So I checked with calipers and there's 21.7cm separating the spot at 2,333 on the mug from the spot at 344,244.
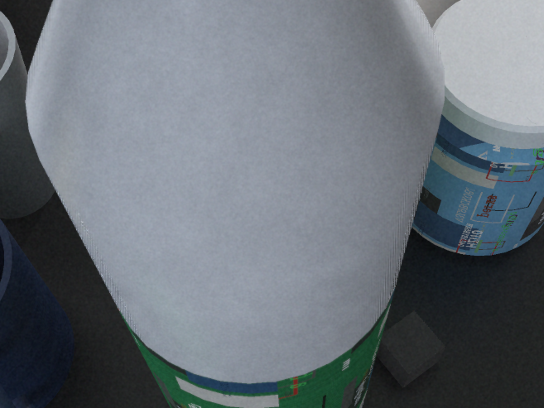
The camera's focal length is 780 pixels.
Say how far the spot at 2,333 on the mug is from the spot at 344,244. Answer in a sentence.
The 3D distance between the spot at 2,333 on the mug and the spot at 344,244 comes to 21.7cm.
